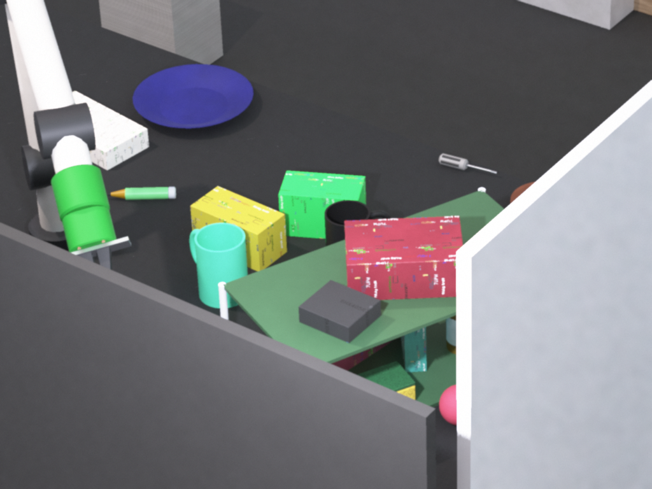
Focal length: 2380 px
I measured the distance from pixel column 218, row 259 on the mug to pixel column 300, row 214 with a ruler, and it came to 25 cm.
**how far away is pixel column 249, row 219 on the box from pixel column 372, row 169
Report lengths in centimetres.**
36

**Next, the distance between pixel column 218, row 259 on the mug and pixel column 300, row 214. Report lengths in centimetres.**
25

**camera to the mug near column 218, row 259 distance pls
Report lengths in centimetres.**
402

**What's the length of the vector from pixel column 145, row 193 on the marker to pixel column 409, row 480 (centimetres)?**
117

